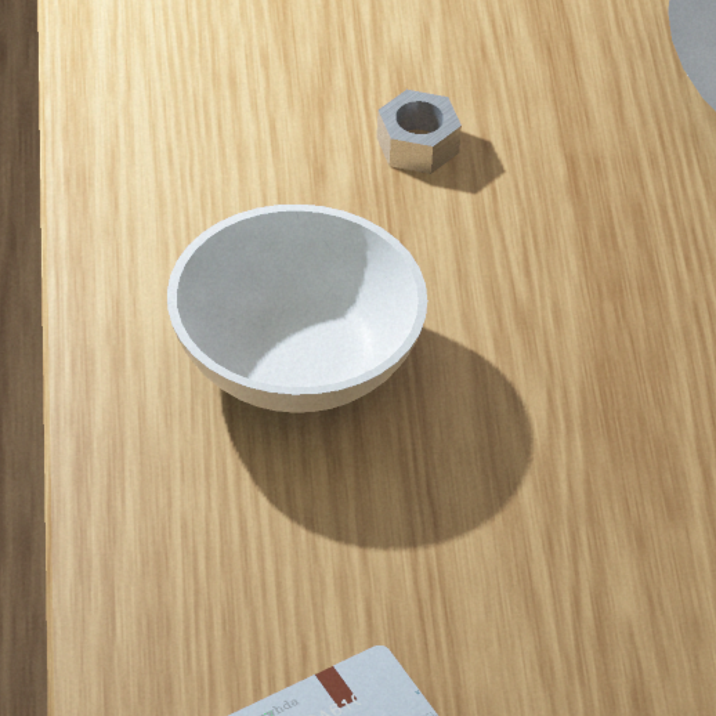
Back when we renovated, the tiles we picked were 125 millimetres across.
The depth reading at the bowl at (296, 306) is 968 millimetres.
